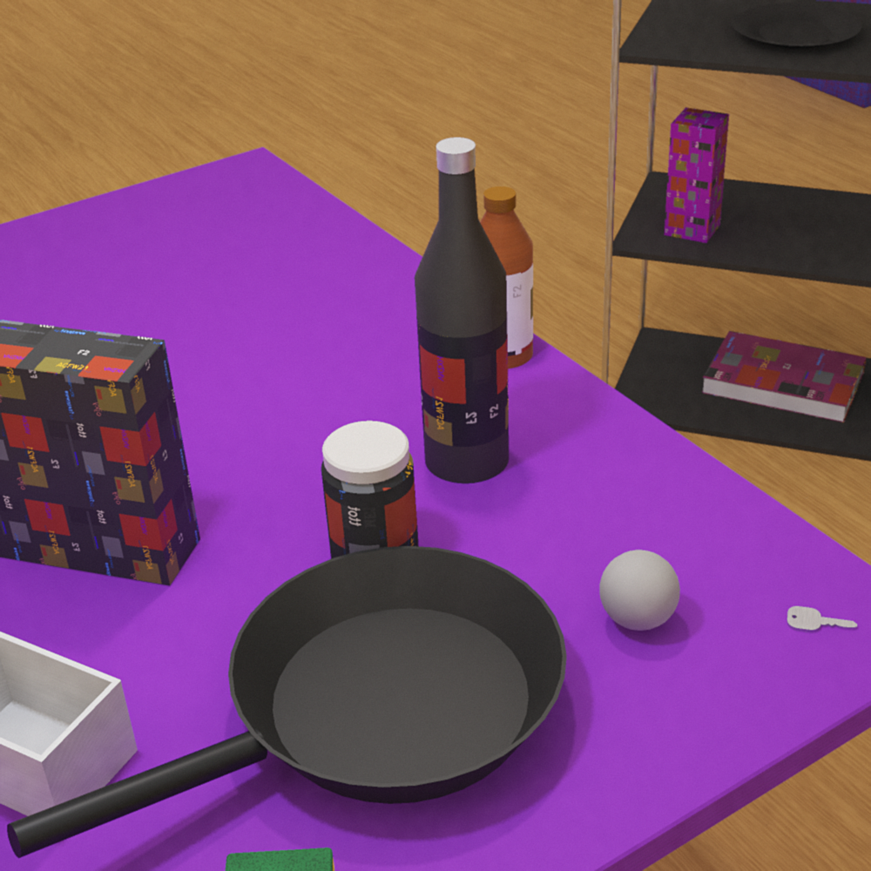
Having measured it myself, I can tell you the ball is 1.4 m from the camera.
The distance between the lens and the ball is 1.4 m.
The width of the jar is 0.096 m.
